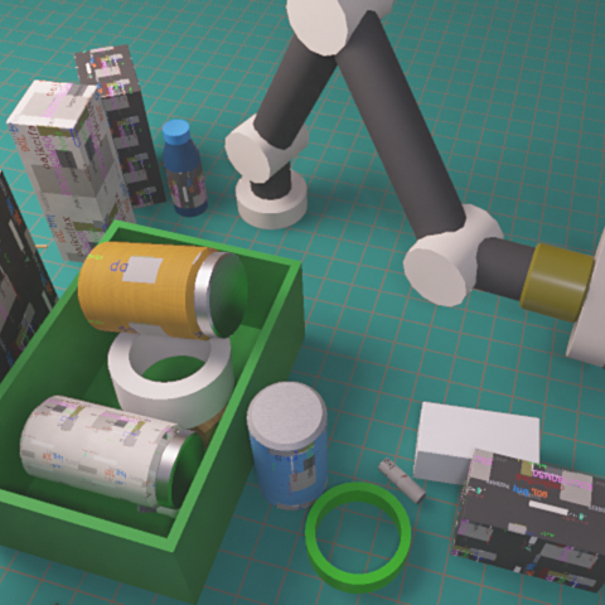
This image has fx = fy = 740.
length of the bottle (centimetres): 12.5
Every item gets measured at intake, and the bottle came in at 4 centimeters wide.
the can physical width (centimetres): 6.3
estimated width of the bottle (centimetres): 4
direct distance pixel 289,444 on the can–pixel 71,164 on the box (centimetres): 38.8
